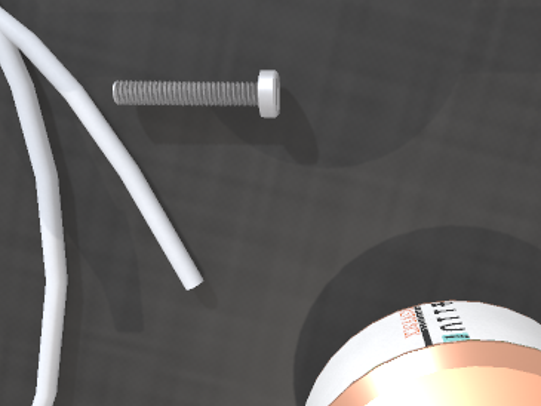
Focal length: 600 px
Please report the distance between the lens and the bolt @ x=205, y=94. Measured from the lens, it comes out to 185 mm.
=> 185 mm, going by the figure you gave.
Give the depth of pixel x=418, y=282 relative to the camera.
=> Depth: 197 mm.
